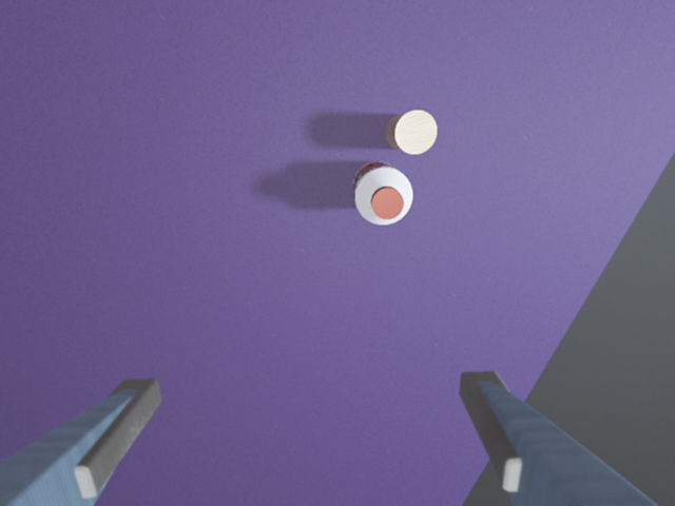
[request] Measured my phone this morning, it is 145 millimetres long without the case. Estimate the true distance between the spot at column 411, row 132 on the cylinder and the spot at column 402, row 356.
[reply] 328 millimetres
